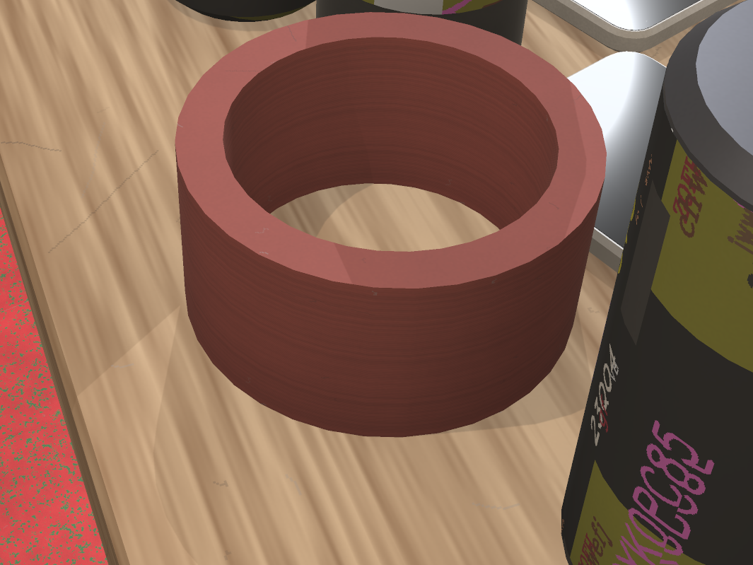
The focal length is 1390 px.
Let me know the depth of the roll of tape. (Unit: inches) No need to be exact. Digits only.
11
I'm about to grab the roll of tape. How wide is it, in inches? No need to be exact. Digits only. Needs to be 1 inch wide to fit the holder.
4
